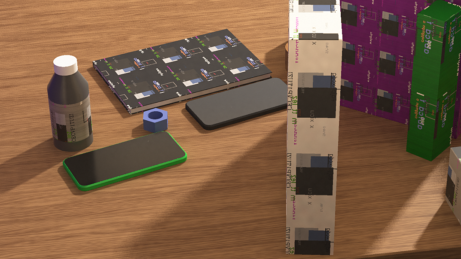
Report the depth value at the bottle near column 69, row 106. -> approximately 1.46 metres
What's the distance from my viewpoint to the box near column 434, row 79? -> approximately 1.39 metres
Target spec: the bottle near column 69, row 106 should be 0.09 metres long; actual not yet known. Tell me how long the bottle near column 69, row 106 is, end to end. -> approximately 0.13 metres
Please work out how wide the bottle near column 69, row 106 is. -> approximately 0.05 metres
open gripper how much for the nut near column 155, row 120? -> approximately 0.03 metres
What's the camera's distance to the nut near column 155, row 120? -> approximately 1.52 metres
